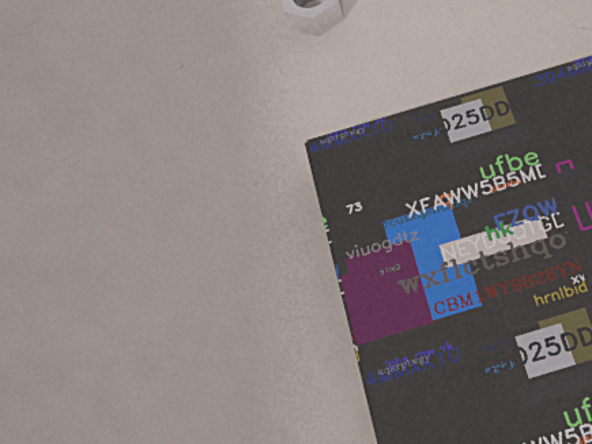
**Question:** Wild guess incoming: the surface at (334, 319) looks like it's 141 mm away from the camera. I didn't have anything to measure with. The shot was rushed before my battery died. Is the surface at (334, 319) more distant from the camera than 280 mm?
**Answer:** Yep.

